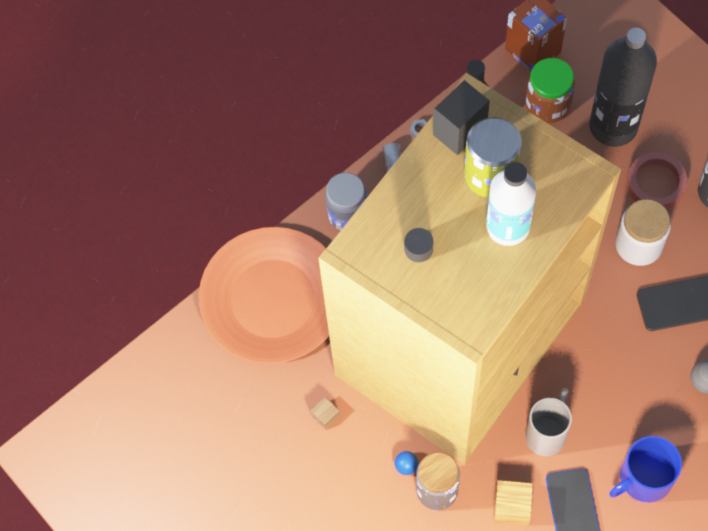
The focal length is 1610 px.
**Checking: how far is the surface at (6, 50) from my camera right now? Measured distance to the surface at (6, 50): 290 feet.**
Roughly 12.2 feet. The 290 feet figure must have the wrong number or unit.

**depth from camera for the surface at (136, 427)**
about 8.8 feet

